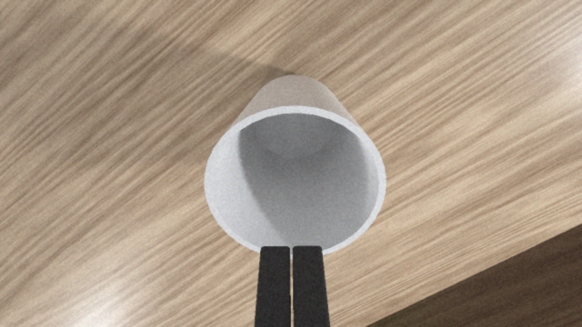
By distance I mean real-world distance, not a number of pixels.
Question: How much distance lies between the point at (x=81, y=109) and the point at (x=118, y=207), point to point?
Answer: Approximately 7.2 cm.

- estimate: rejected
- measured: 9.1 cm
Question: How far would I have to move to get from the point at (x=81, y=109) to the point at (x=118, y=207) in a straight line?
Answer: 9.1 cm.

